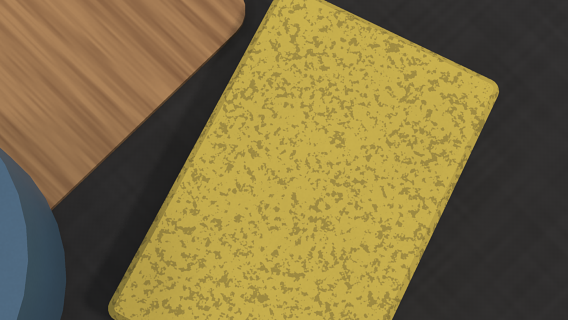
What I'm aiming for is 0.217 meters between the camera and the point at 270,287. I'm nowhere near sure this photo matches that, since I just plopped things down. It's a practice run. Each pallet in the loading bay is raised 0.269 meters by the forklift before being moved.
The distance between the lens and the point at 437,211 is 0.279 meters.
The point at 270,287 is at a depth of 0.273 meters.
